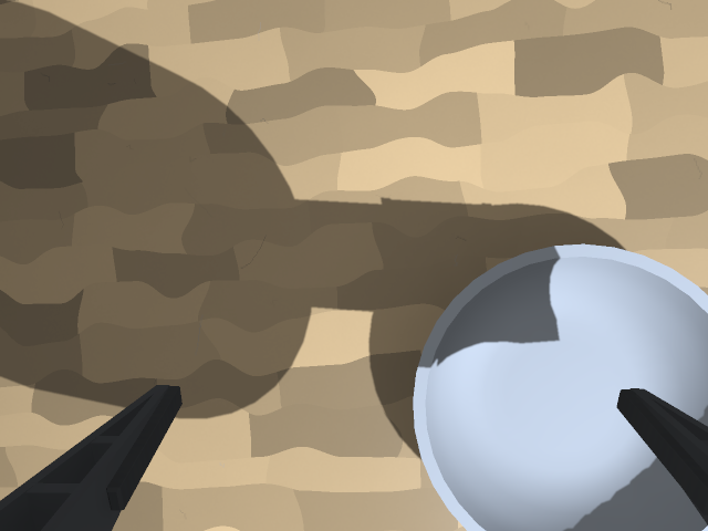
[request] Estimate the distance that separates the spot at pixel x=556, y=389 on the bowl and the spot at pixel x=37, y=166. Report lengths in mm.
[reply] 172 mm
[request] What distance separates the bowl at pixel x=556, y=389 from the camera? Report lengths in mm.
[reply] 131 mm
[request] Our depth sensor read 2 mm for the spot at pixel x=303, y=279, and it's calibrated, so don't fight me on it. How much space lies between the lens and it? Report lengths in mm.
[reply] Roughly 144 mm. The 2 mm figure must have the wrong number or unit.
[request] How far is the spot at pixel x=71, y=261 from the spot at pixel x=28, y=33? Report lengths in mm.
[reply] 77 mm
